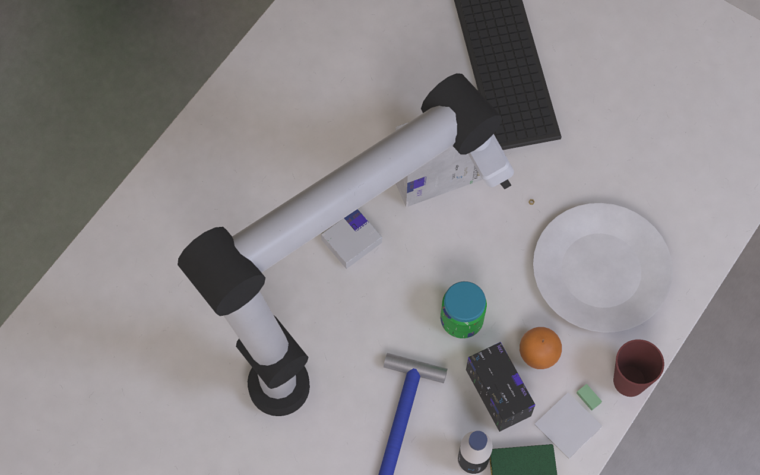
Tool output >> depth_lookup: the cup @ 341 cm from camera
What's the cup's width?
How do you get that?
Depth = 341.0 cm, as given
Edge pixels: (614, 383), (657, 348)
Apparent size = sqrt((657 - 614)^2 + (383 - 348)^2) = 55 px
Focal length: about 1440 px
Real size = depth * apparent size / focal length = 341.0 * 55 / 1440 = 13.0 cm
